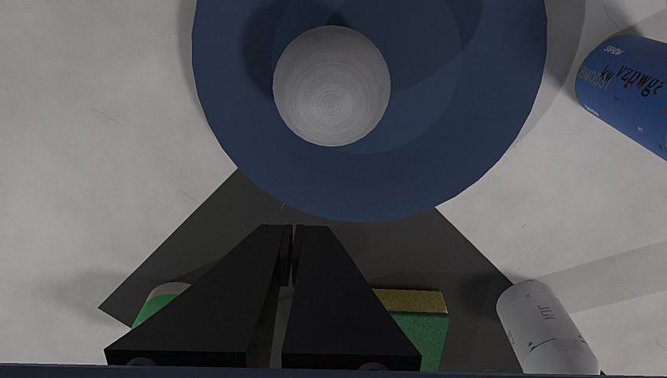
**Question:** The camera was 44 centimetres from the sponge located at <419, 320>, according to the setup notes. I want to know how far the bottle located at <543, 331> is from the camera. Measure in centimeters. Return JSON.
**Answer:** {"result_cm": 40.9}

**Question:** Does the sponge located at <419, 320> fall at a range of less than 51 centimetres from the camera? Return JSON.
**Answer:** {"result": true}

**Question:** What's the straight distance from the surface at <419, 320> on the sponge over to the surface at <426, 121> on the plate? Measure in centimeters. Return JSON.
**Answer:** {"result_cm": 19.8}

